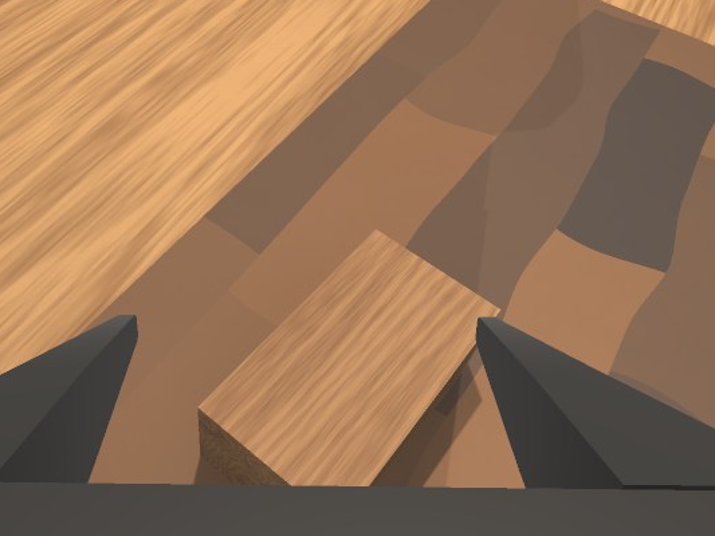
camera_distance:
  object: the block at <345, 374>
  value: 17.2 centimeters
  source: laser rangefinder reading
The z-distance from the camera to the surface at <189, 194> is 24.2 centimeters.
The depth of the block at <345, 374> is 17.2 centimeters.
